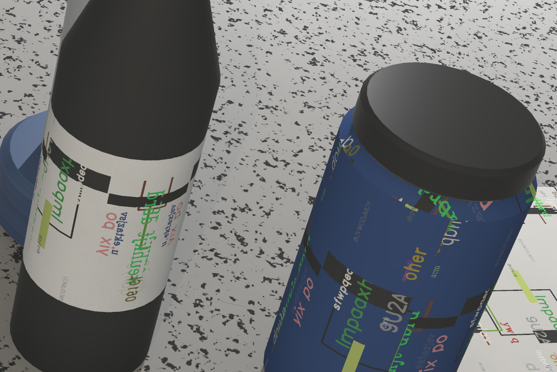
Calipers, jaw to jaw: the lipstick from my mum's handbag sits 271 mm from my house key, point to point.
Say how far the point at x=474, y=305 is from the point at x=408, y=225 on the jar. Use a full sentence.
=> Measured in 3D, the distance from the point at x=408, y=225 on the jar to the point at x=474, y=305 is 55 mm.
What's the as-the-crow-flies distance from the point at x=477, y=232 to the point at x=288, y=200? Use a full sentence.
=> The segment joining the point at x=477, y=232 and the point at x=288, y=200 has a length of 210 mm.
